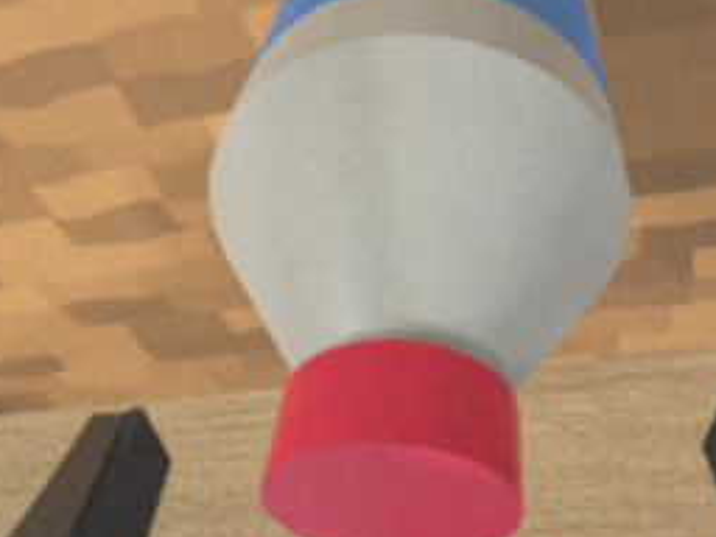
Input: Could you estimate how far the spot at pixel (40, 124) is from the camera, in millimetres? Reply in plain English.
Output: Roughly 234 millimetres.
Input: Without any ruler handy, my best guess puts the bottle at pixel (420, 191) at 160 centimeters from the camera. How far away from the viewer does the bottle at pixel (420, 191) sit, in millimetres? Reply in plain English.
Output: Somewhere near 77 millimetres.
